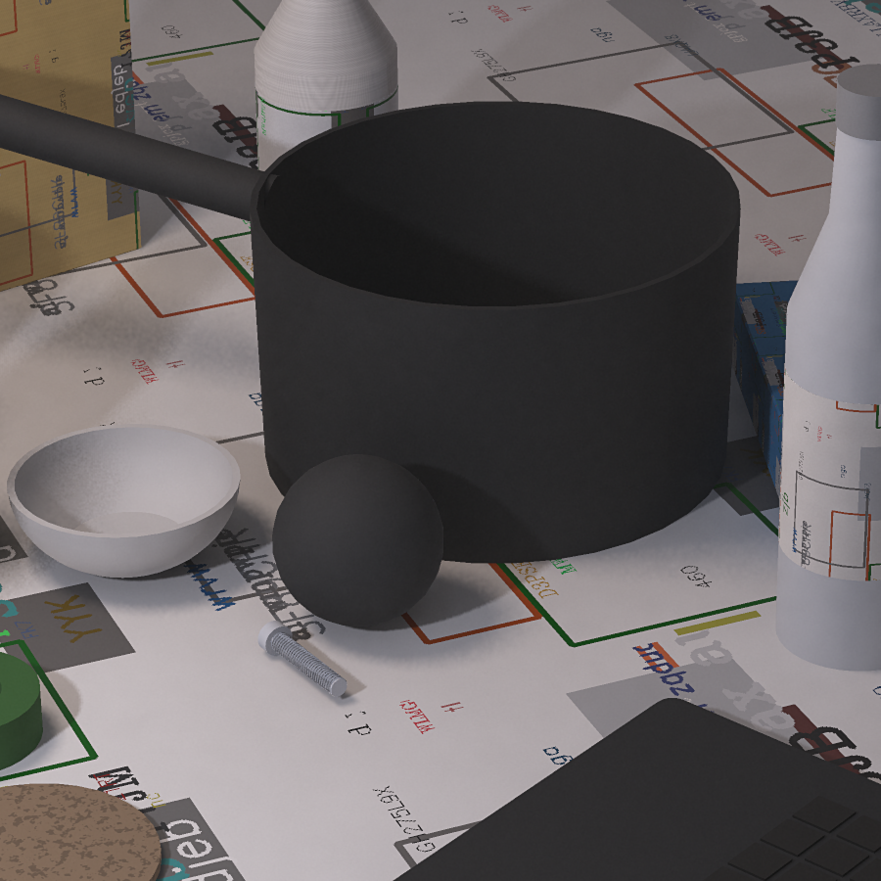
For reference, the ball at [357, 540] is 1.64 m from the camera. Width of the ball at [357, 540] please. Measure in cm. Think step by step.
Depth ≈ 164.0 cm (as stated)
Opposite edges: (272, 540), (442, 540)
Apparent size = 442 − 272 = 170 px
Focal length ≈ 3970 px
Physical size = depth × apparent size / focal length = 164.0 × 170 / 3970 = 7.0 cm
